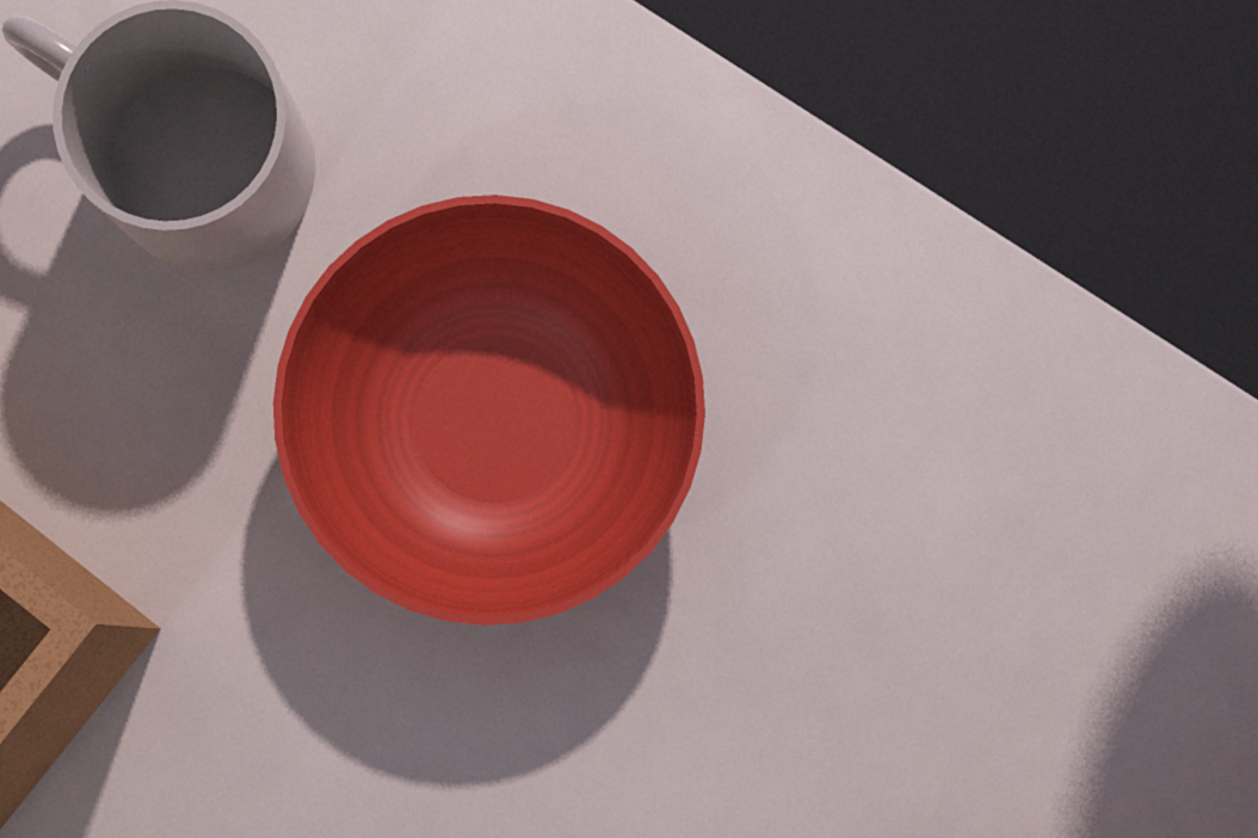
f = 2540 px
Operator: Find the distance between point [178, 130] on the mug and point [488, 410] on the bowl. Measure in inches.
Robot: Around 6.1 in.
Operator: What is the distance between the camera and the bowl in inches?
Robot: About 36.5 in from the camera.
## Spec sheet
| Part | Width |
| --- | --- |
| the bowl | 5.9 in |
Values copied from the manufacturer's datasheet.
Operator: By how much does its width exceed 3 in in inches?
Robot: That would be 2.9 in.
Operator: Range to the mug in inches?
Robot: 37 in from the camera.
